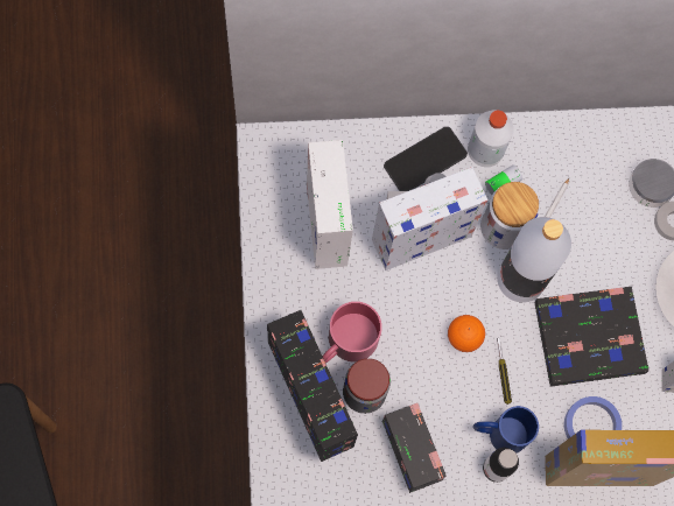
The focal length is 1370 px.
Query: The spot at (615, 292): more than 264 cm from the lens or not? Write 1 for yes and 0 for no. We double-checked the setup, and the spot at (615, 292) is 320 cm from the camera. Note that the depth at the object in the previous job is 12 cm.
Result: 1
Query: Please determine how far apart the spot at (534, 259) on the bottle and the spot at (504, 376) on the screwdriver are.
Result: 36 cm
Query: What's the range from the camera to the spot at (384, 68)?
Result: 364 cm
